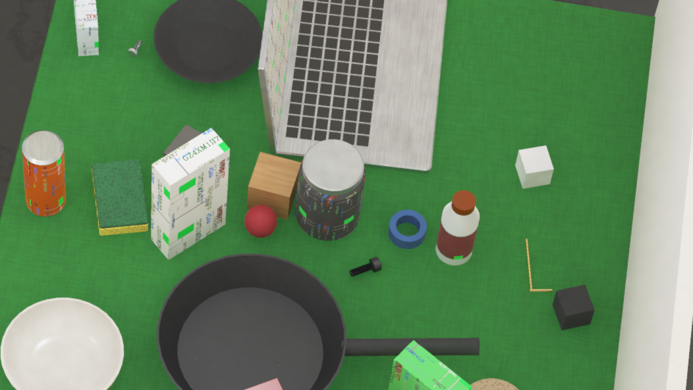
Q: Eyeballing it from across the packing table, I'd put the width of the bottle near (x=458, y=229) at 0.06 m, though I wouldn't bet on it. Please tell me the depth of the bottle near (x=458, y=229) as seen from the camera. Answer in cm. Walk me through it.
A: Actual size: about 4.8 cm
Opposite edges: (440, 223), (476, 231)
Apparent size = sqrt((476 - 440)^2 + (231 - 223)^2) = 37 px
Focal length: about 2610 px
Distance from the camera = focal length * actual size / apparent size = 2610 * 4.8 / 37 = 338.6 cm
